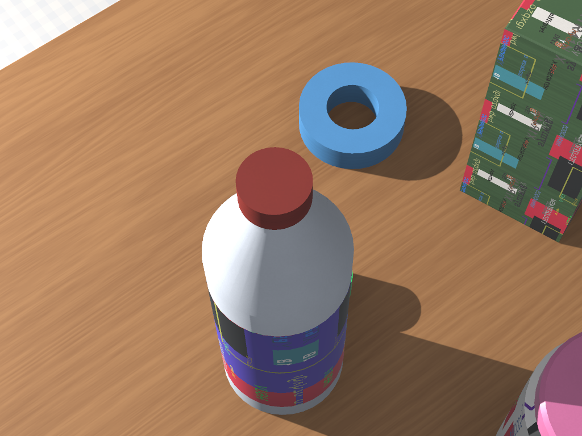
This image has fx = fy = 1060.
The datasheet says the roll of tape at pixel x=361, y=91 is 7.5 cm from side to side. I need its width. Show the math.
True size = 7.5 cm (from the question)
Answer: 7.5 cm
